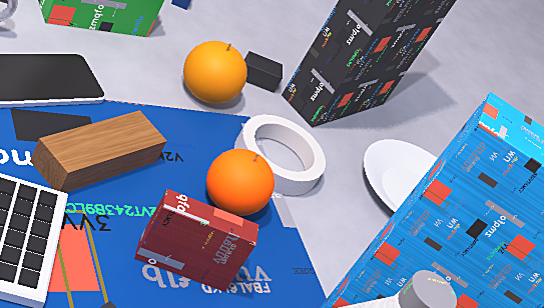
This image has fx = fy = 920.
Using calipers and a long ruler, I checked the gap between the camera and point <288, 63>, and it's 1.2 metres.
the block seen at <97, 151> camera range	0.88 metres
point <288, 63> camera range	1.2 metres
